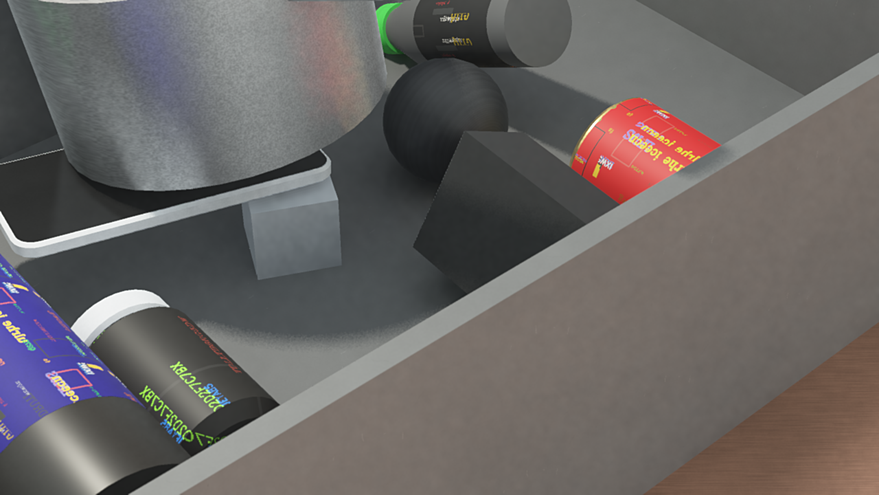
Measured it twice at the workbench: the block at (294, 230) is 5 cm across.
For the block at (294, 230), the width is 5 cm.
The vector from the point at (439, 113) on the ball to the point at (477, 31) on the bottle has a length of 6 cm.
